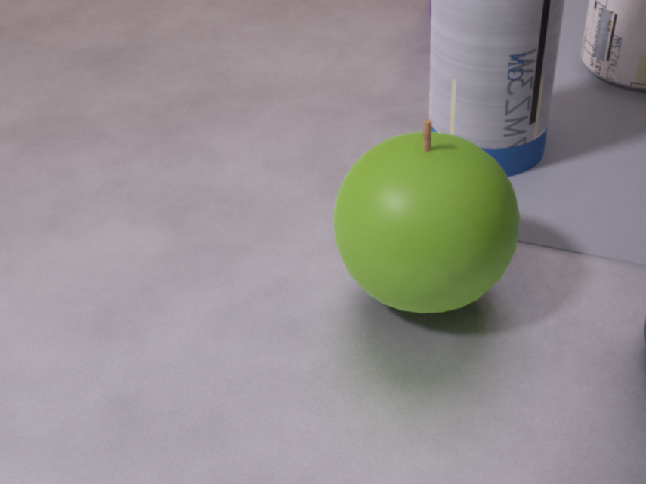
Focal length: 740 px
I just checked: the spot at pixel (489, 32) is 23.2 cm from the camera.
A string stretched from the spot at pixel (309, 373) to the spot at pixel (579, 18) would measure 26.5 cm.
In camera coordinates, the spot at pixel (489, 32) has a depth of 23.2 cm.
